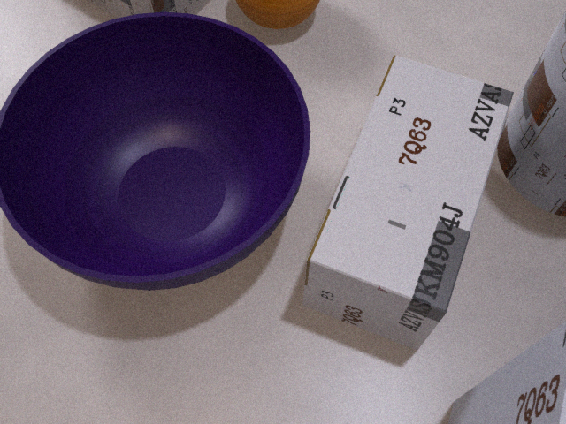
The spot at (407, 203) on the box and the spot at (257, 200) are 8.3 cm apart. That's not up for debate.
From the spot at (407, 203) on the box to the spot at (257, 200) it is 8.3 cm.
